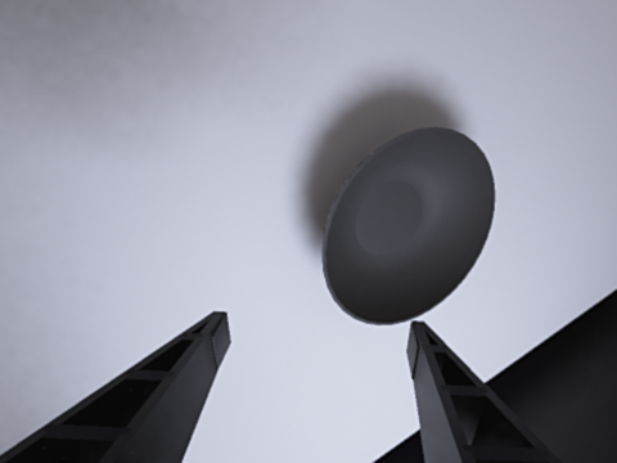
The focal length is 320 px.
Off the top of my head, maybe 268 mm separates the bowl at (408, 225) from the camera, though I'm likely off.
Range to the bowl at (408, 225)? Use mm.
326 mm
